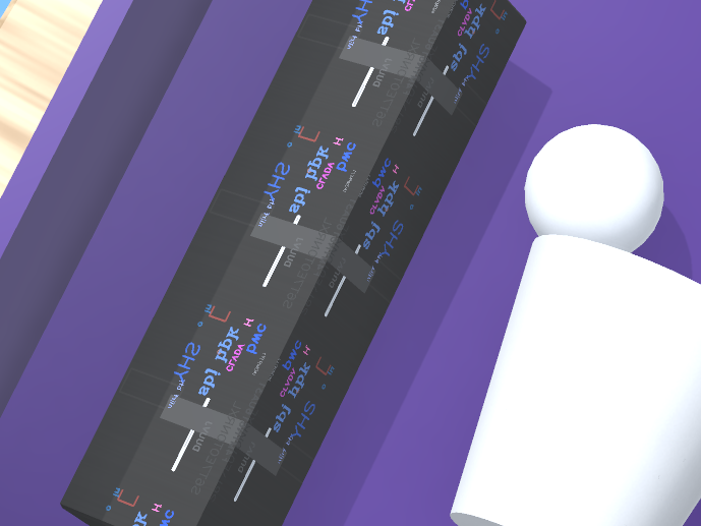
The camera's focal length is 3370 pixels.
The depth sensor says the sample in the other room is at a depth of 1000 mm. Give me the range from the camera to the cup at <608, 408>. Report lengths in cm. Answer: 89.9 cm
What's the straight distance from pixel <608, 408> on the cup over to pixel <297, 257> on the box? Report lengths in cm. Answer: 9.8 cm
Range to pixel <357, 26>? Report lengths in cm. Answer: 95.4 cm
